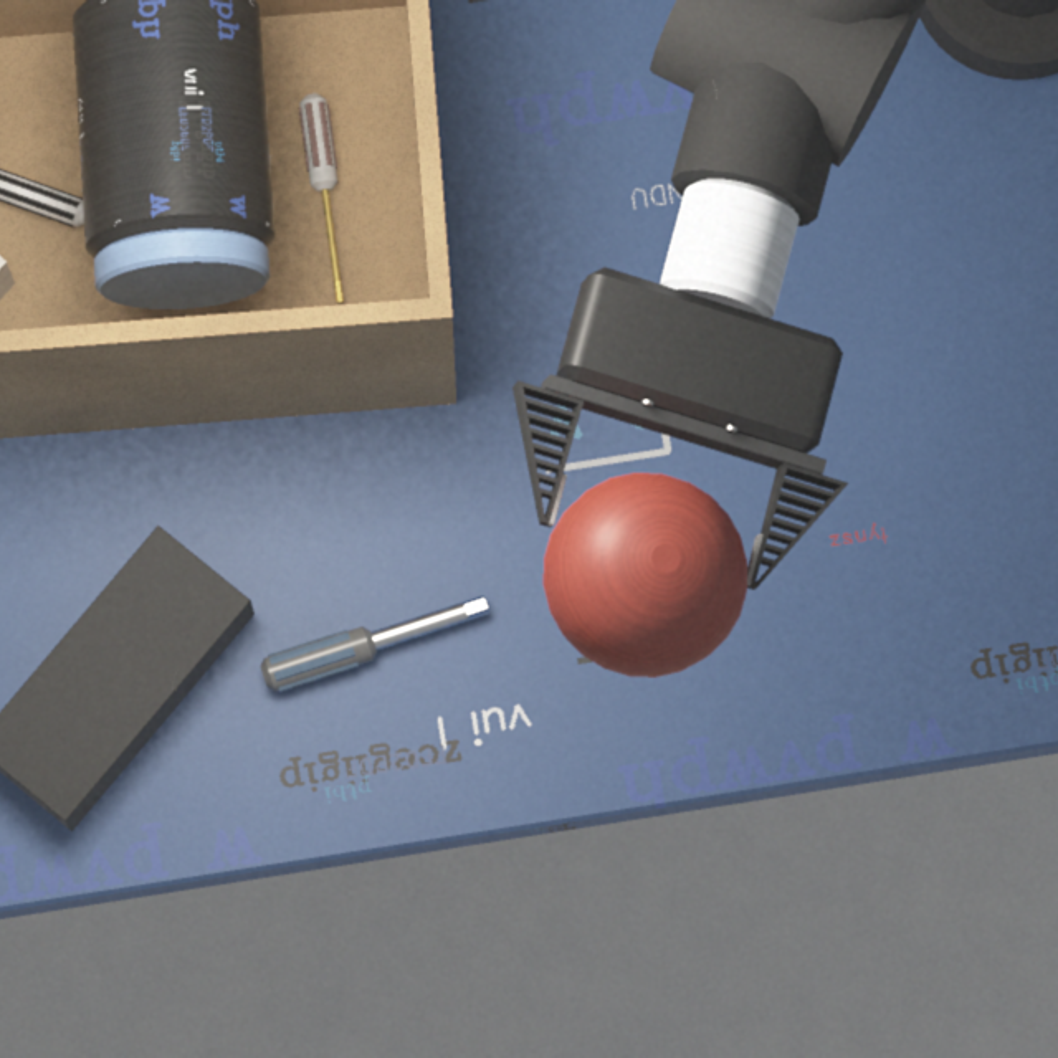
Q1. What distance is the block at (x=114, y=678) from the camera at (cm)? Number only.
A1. 226

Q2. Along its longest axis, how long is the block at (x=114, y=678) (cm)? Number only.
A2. 13

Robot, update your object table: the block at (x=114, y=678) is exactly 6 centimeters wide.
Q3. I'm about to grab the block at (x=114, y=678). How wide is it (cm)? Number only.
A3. 6

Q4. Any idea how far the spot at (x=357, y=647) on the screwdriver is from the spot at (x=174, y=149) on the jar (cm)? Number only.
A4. 25

